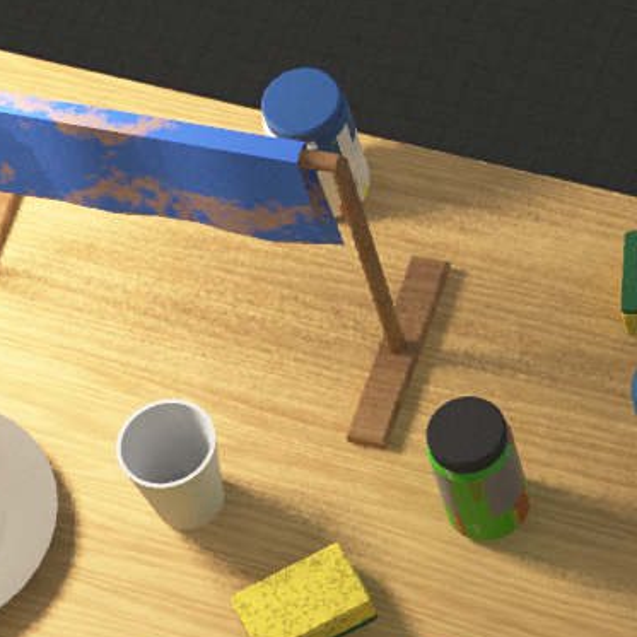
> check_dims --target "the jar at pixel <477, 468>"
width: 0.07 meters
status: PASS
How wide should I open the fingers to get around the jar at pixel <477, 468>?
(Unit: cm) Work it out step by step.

Real size ≈ 7.0 cm, as given
Answer: 7.0 cm
